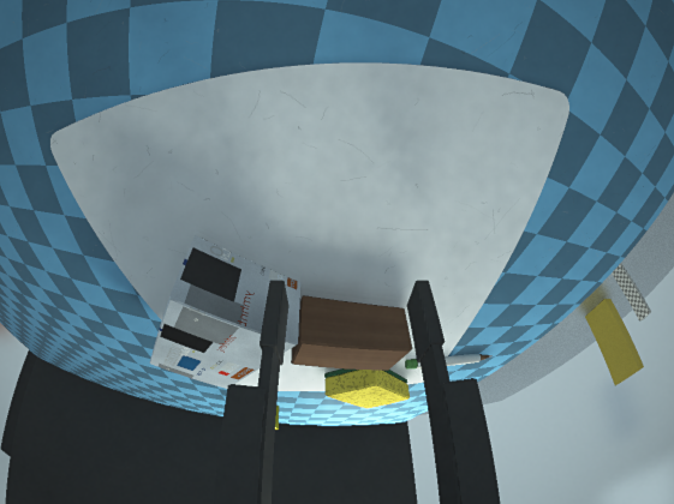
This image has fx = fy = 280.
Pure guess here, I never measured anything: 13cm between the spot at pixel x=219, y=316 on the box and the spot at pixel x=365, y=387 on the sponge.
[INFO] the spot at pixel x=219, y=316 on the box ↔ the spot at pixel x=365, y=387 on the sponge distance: 19cm
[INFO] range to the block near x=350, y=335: 17cm
